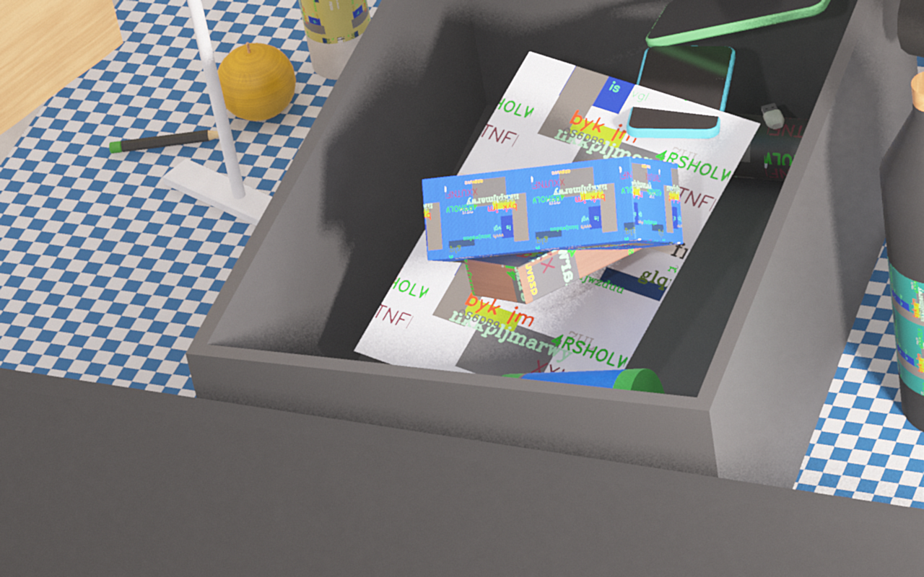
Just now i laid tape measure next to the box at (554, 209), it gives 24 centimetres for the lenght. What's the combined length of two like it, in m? 0.48 meters.
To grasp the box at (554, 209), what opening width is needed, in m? 0.08 meters.
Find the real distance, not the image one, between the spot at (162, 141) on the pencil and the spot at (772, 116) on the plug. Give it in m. 0.7 meters.
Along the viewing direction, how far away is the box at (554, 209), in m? 3.51 meters.
